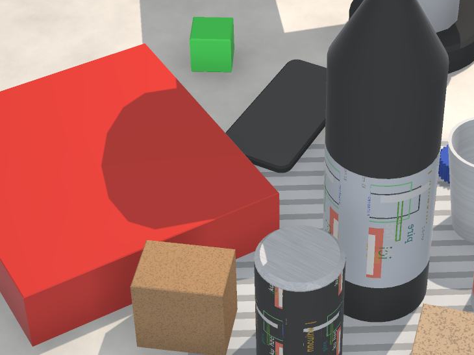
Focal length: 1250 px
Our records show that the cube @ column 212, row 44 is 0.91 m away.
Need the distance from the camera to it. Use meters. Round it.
0.91 m
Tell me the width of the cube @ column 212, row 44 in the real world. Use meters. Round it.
approximately 0.03 m
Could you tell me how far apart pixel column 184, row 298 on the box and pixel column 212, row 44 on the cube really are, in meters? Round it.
approximately 0.27 m
